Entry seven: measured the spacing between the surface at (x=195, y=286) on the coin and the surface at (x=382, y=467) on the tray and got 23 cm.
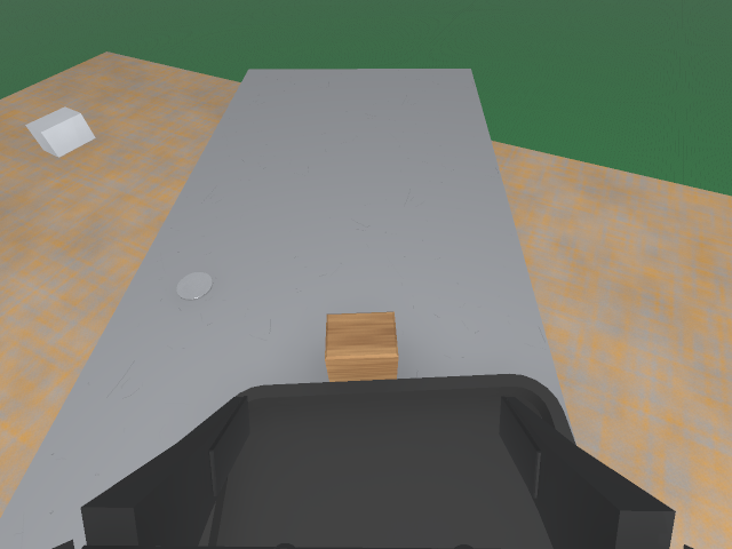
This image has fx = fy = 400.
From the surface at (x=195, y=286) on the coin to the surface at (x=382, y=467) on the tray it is 23 cm.
